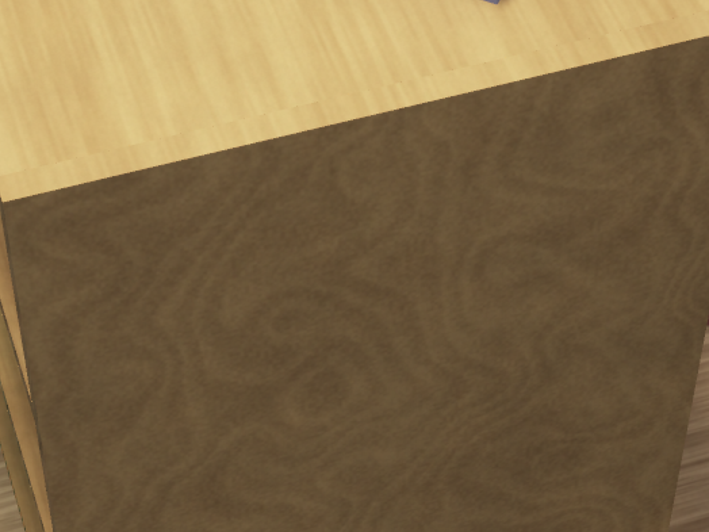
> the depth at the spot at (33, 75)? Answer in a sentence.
The depth is 87 cm.
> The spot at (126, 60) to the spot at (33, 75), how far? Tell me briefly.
About 3.4 cm.
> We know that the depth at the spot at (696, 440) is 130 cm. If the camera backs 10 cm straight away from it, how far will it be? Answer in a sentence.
It works out to 140 cm.
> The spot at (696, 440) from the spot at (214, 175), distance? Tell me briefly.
51.5 cm
